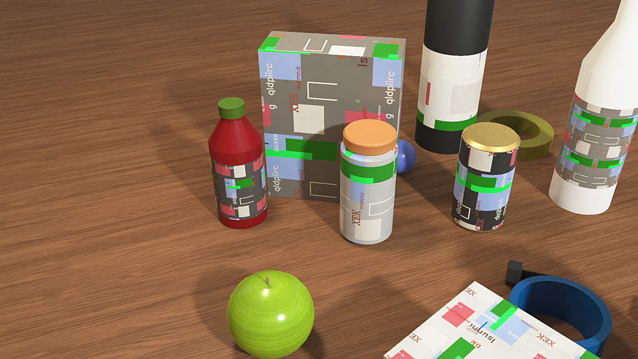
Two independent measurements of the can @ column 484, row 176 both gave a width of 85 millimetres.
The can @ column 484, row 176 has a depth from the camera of 887 millimetres.
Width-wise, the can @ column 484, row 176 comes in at 85 millimetres.
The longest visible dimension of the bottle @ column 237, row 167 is 219 millimetres.
